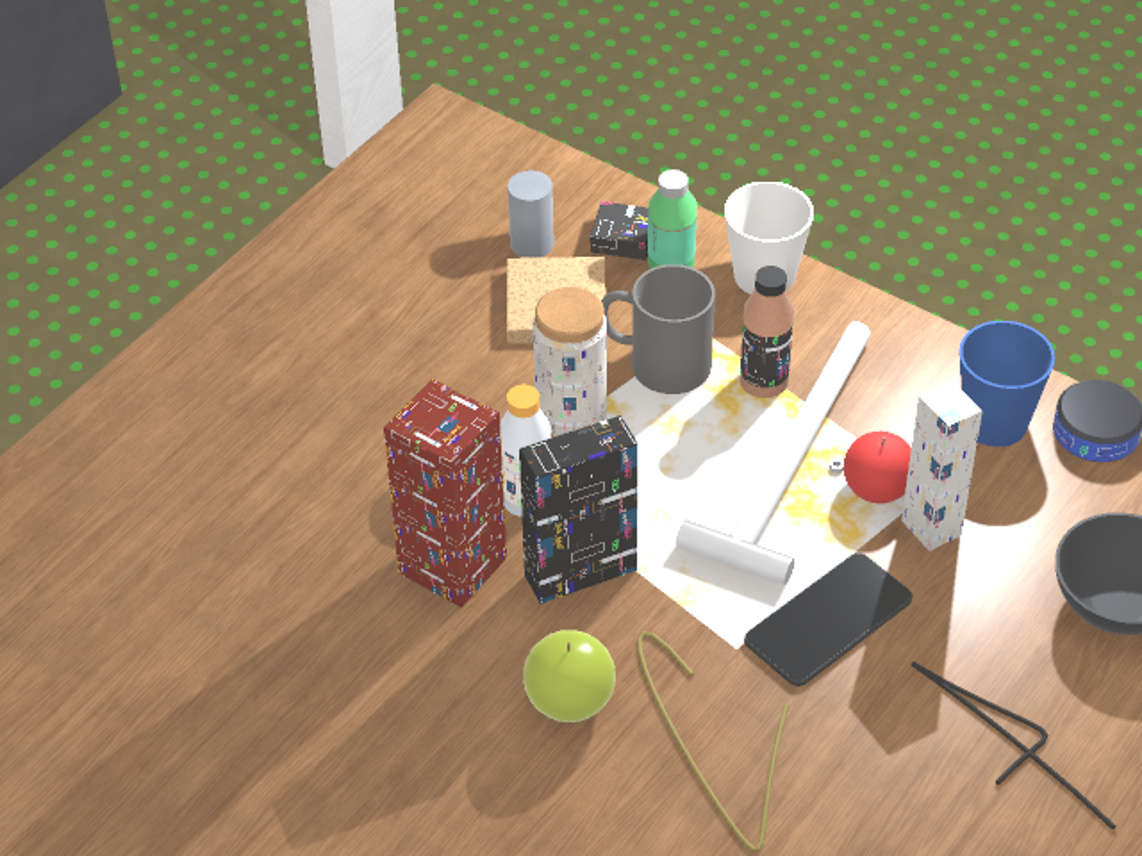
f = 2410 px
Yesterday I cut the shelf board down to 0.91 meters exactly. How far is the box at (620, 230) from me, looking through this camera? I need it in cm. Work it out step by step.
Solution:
True size ≈ 5.7 cm
Edges: (594, 226), (647, 234)
Size in the image = sqrt((647 - 594)^2 + (234 - 226)^2) = 54 px
Depth = focal length * true size / size in the image = 2410 * 5.7 / 54 = 254.4 cm
